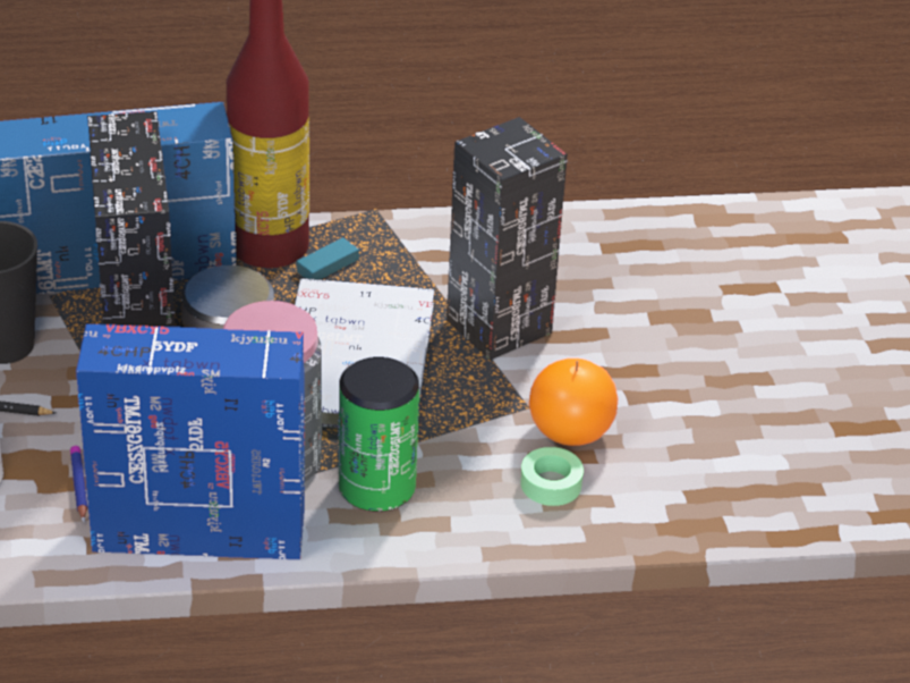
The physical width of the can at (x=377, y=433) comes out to 0.06 m.
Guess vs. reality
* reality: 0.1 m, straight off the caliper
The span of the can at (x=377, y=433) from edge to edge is 0.1 m.
